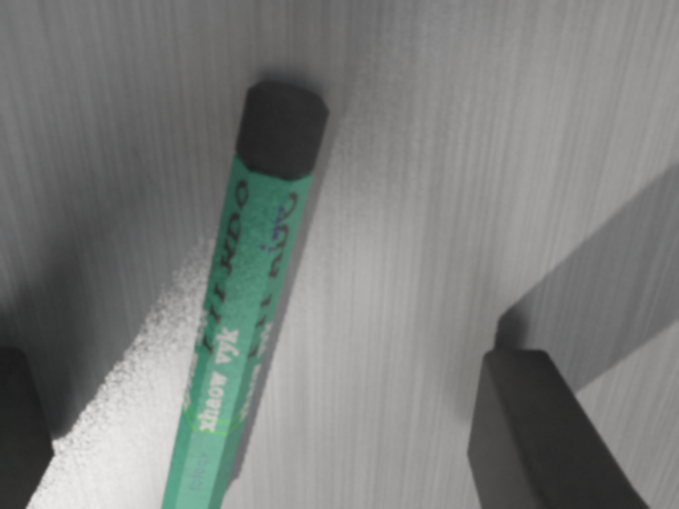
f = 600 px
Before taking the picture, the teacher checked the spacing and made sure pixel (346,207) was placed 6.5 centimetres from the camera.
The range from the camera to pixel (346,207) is 6.5 centimetres.
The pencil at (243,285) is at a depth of 6.1 centimetres.
